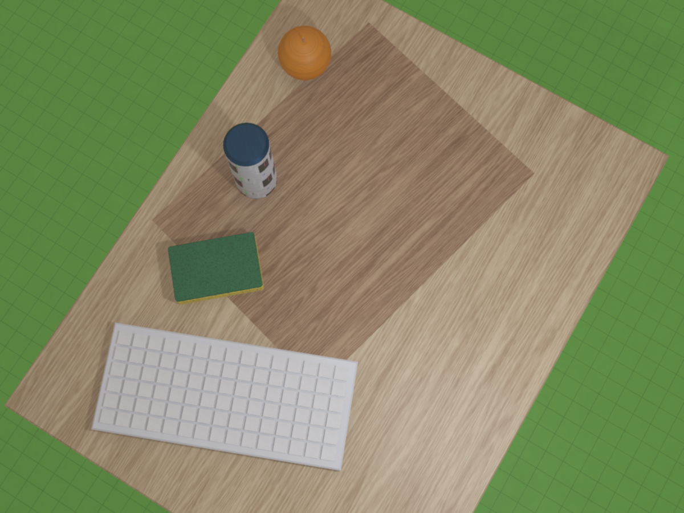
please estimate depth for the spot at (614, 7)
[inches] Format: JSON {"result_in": 82.1}
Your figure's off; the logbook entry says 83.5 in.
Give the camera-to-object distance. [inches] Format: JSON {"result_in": 83.5}
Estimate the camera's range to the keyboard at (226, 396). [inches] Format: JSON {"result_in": 43.6}
